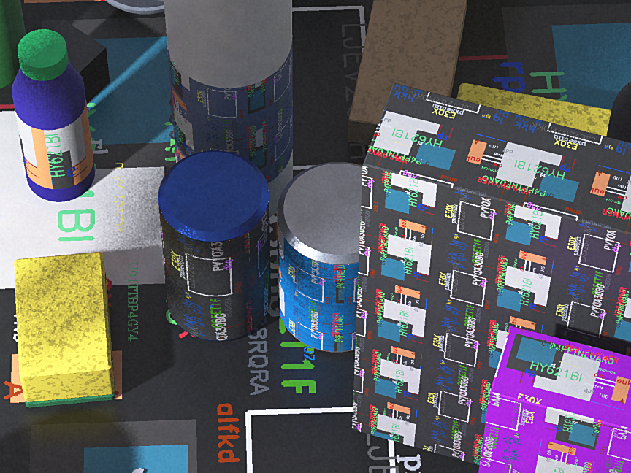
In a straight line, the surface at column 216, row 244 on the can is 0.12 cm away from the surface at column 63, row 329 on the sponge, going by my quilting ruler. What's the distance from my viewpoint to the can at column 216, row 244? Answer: Around 1.37 meters
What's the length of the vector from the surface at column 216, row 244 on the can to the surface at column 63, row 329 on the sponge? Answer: Roughly 0.12 meters. The 0.12 cm figure must have the wrong number or unit.
